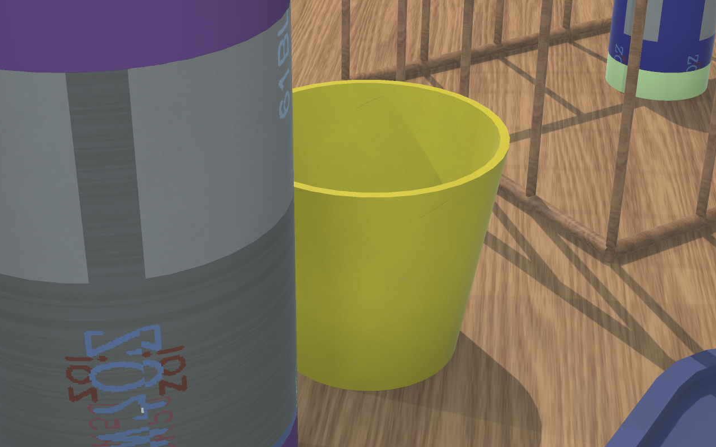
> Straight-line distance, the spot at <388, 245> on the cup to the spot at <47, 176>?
5.5 in
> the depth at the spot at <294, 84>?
25.2 in
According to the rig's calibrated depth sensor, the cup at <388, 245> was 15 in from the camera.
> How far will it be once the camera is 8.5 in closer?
6.5 in
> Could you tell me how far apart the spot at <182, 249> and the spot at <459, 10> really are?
20.1 in
